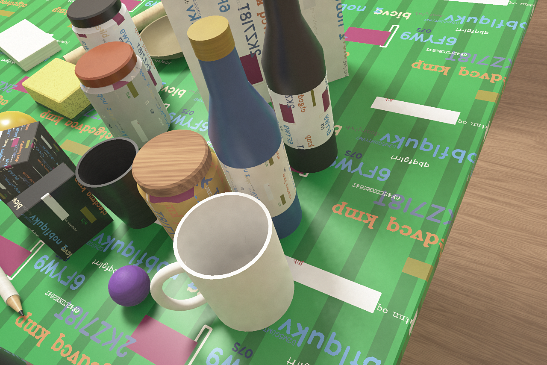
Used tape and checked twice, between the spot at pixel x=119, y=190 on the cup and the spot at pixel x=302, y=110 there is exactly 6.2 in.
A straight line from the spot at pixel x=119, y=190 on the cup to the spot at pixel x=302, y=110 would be 6.2 in long.
